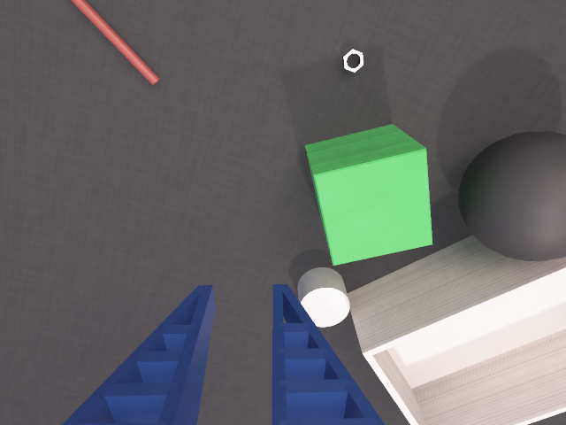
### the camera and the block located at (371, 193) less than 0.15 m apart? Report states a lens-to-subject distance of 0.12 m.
yes

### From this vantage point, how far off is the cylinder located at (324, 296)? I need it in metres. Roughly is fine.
about 0.16 m

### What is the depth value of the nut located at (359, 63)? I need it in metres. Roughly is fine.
about 0.13 m

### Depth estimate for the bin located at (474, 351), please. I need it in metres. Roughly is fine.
about 0.2 m

